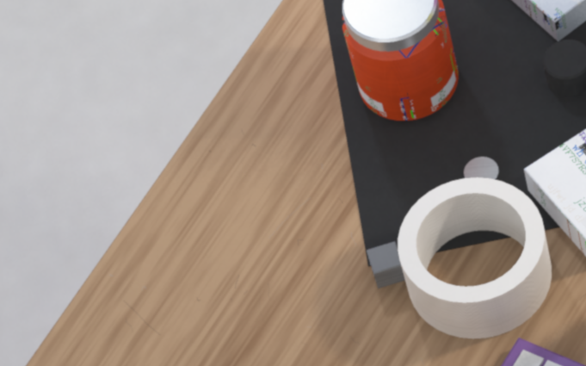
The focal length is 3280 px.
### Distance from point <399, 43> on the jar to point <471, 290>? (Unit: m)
About 0.19 m.

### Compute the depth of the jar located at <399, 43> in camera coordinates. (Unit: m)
About 2.29 m.

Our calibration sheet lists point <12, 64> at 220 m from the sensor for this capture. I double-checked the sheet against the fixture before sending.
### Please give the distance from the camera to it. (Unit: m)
It looks closer to 3.65 m, so I'd double-check that 220 m.

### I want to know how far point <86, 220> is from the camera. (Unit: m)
About 3.52 m.

